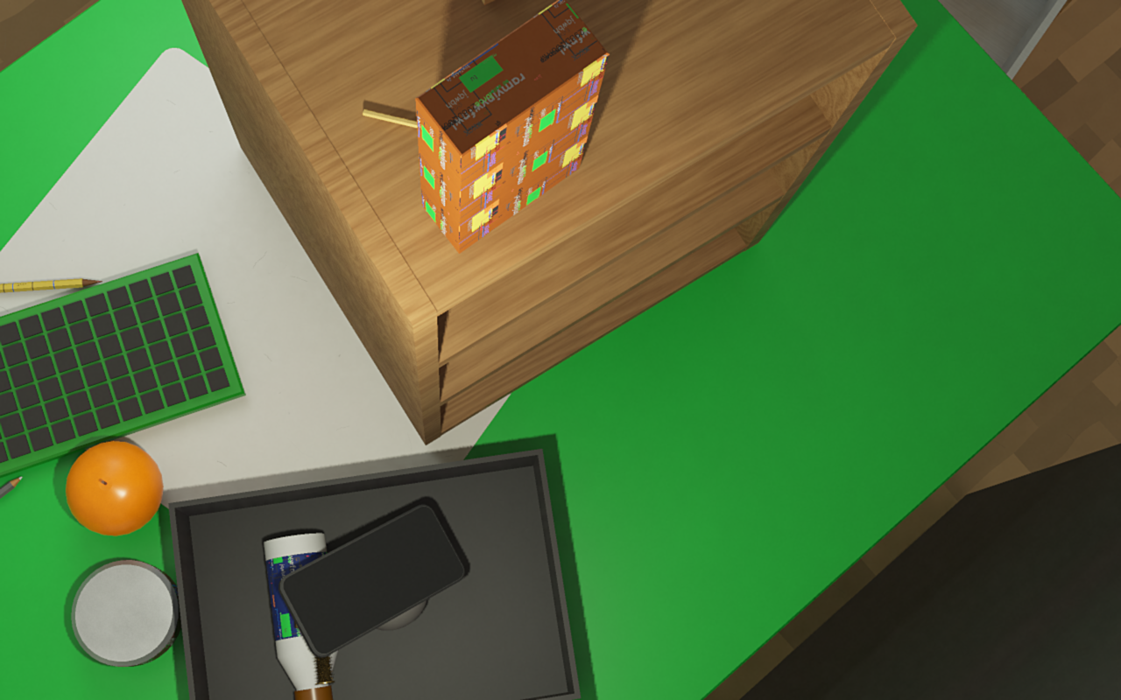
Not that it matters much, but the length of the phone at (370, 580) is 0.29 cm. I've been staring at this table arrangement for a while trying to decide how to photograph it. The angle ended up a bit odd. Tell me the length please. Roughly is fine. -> It looks closer to 14 cm, so I'd double-check that 0.29 cm.
